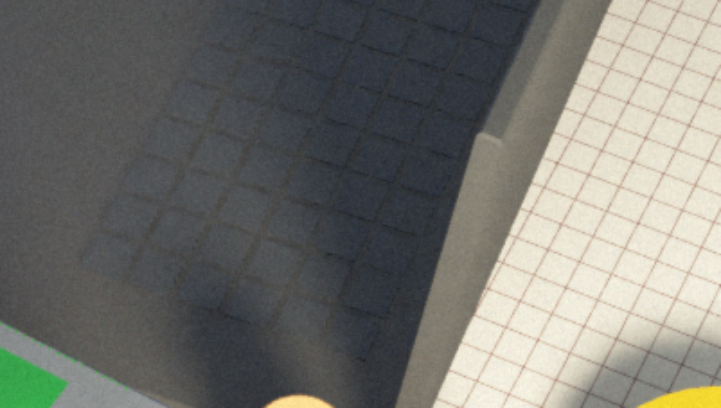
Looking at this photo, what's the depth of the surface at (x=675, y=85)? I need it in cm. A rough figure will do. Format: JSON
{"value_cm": 109}
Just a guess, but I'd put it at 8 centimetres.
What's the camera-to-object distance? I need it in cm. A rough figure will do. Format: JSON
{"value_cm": 109}
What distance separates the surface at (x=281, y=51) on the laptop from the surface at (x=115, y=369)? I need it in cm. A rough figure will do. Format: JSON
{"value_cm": 15}
